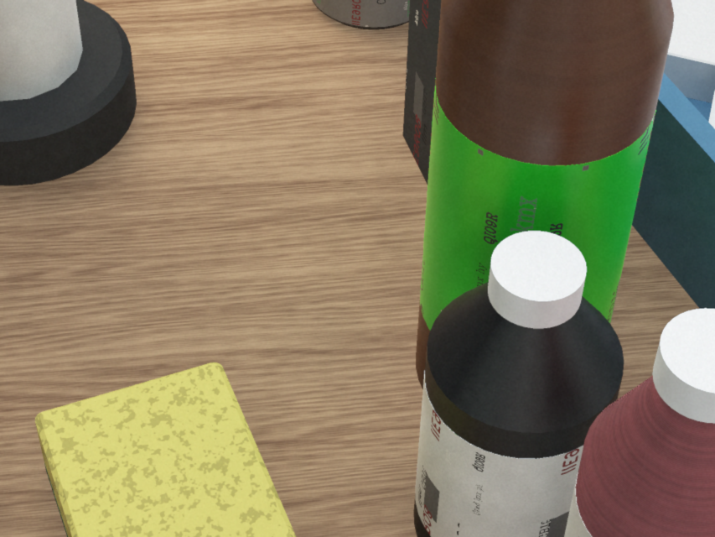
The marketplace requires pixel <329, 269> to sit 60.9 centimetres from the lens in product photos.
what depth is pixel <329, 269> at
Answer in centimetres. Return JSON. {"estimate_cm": 68.3}
